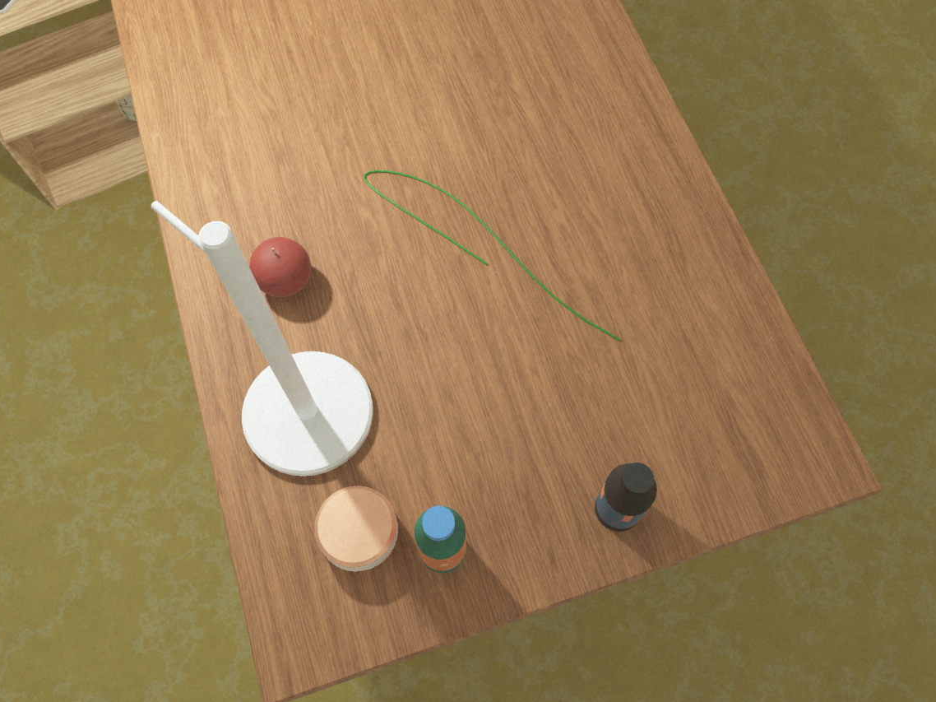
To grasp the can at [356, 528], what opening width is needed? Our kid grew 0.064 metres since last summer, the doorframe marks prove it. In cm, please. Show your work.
Depth ≈ 88.2 cm
Edge pixels: (322, 551), (391, 505)
Apparent size = √((391 - 322)² + (551 - 505)²) = 83 px
Focal length ≈ 850 px
Actual size = depth × apparent size / focal length = 88.2 × 83 / 850 = 8.6 cm
